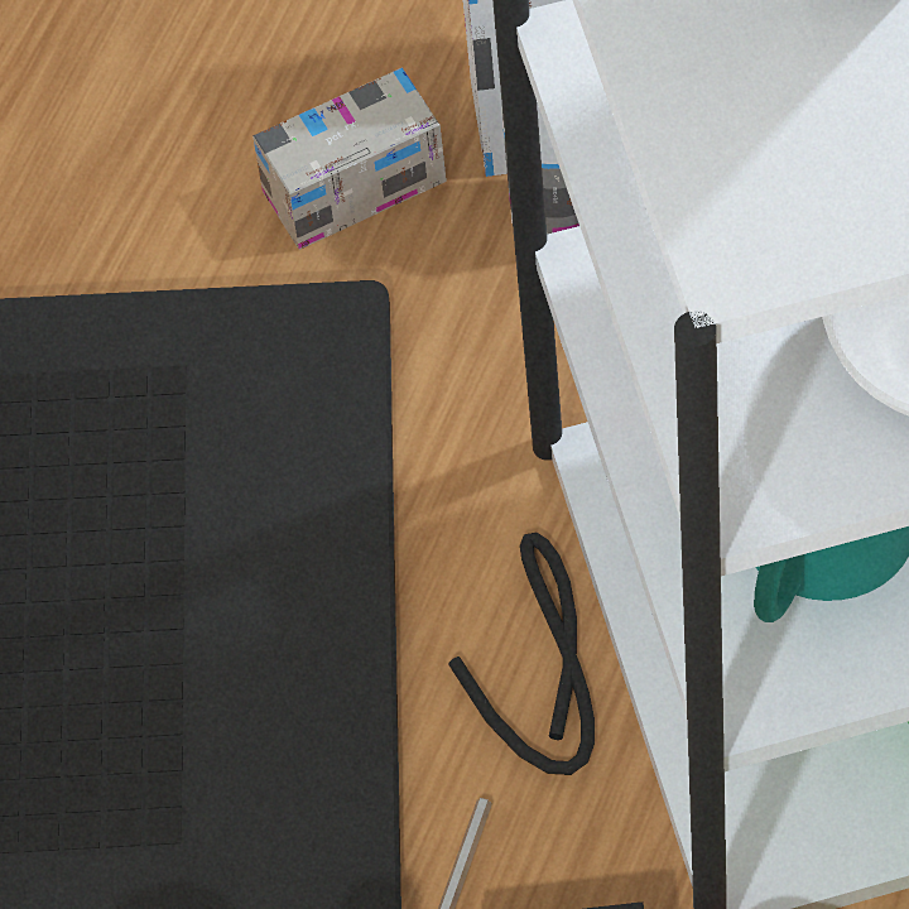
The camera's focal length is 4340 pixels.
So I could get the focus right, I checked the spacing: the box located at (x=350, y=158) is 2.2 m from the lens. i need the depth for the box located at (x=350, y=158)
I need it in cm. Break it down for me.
Distance ≈ 220.0 cm (given)
Answer: 220.0 cm
